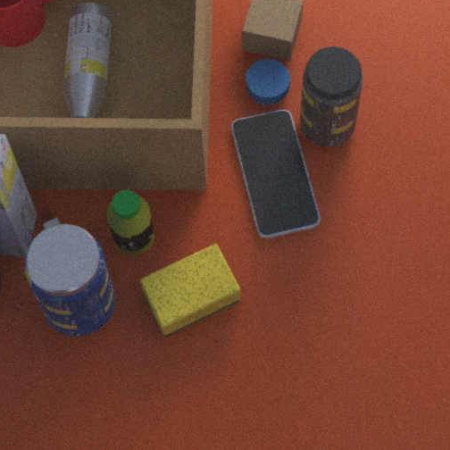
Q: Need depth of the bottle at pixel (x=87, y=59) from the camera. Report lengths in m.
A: Roughly 1.55 meters.
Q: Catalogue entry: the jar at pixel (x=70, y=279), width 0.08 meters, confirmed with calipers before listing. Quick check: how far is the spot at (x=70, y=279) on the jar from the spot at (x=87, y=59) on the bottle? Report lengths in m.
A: Roughly 0.34 meters.
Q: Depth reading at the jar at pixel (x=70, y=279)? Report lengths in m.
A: Roughly 1.36 meters.
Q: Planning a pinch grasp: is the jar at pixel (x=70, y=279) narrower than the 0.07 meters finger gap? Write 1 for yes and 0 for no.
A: 0
